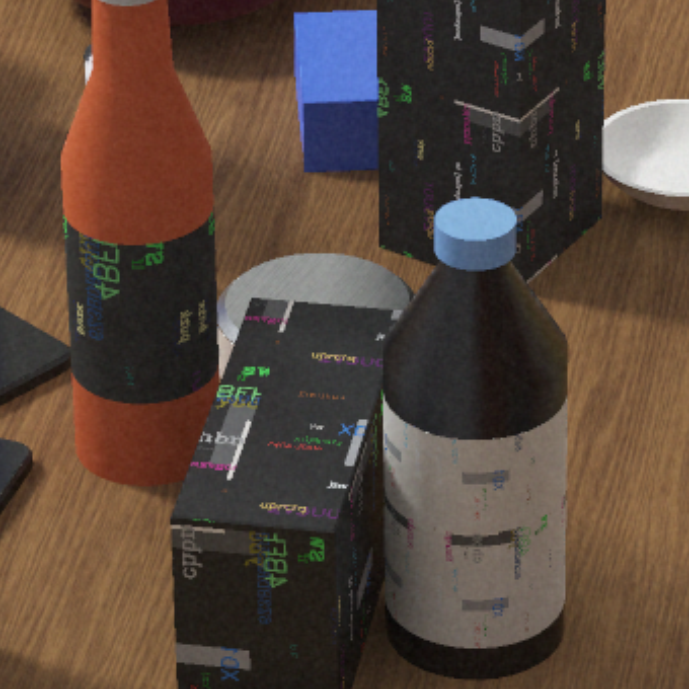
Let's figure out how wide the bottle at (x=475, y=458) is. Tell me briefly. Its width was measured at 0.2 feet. 0.2 feet
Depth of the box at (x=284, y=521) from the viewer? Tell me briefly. The camera is 5.1 feet from the box at (x=284, y=521).
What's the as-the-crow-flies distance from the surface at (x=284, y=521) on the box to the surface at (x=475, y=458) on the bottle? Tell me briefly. Straight line: 0.2 feet.
